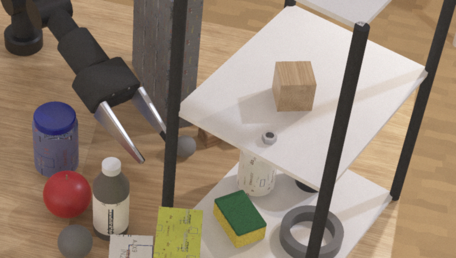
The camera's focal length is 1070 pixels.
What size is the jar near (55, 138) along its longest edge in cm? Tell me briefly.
Estimated 12 centimeters.

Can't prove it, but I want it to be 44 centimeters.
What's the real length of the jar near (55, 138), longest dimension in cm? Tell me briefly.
12 centimeters or so.

